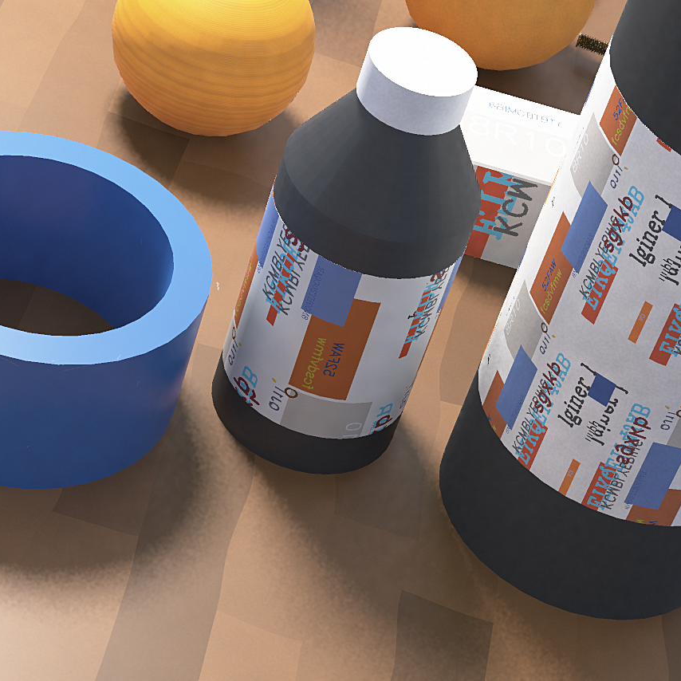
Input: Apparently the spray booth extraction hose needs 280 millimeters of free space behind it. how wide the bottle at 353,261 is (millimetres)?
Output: 55
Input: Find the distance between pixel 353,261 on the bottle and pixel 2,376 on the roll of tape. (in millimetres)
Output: 99
